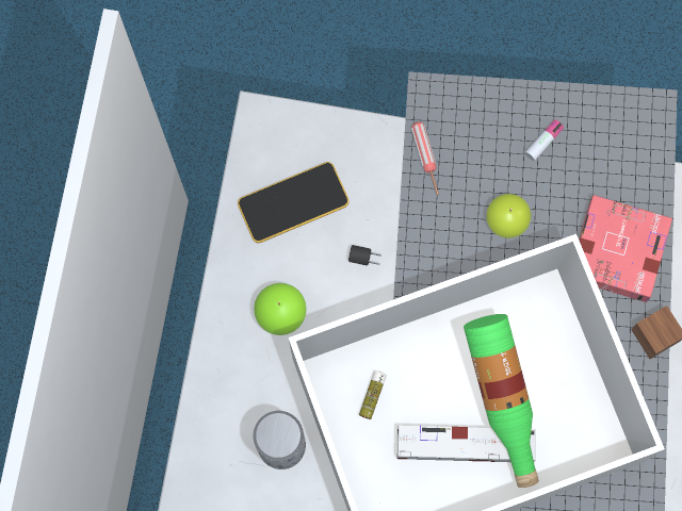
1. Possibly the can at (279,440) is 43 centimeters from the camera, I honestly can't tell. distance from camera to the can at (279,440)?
217 centimeters
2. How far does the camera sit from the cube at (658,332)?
228 centimeters
